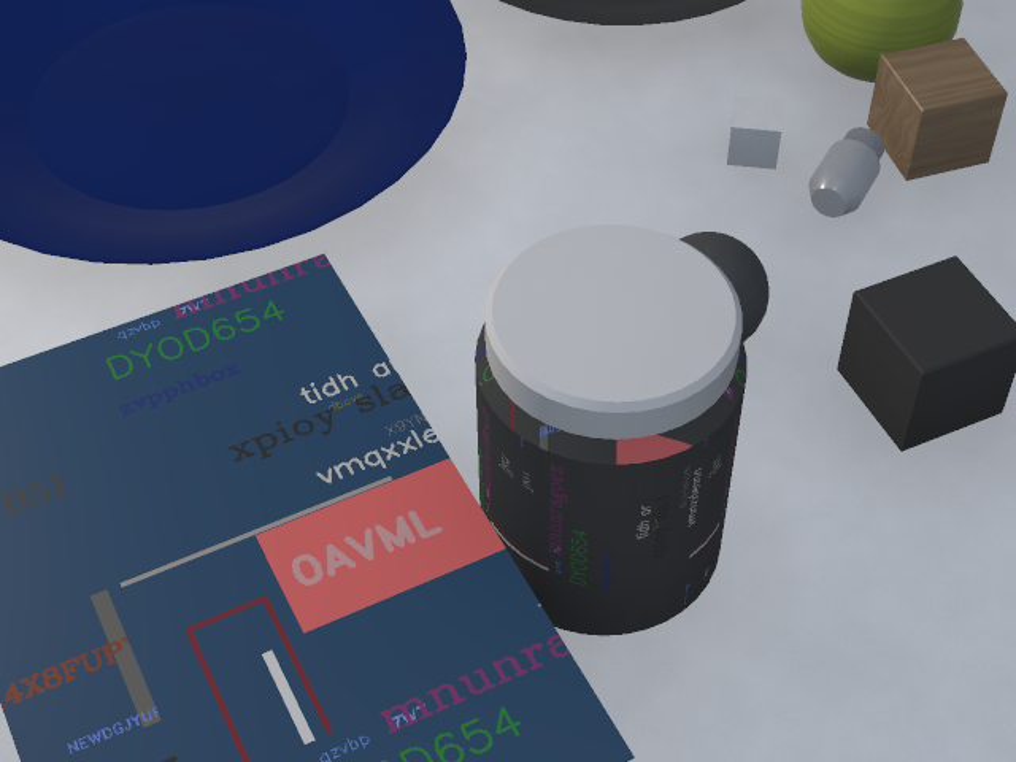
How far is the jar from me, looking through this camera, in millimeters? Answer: 438 millimetres.
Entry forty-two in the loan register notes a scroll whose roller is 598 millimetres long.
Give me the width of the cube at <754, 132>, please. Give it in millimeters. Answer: Maybe 19 millimetres.
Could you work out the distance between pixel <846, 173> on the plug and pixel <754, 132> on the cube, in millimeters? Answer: They're about 42 millimetres apart.
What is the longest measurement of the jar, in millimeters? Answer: Around 126 millimetres, longest side.
